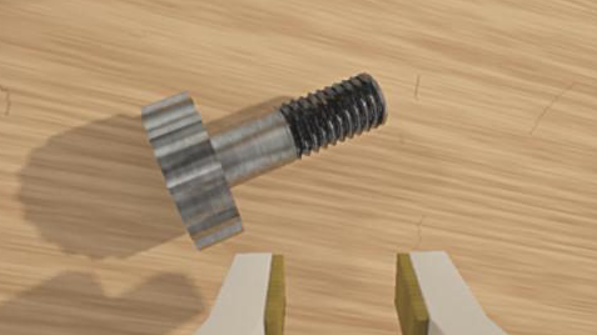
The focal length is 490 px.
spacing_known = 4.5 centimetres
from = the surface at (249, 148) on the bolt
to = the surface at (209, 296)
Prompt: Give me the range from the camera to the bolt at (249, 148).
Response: about 10.5 centimetres

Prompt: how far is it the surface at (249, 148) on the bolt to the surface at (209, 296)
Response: 4.5 centimetres

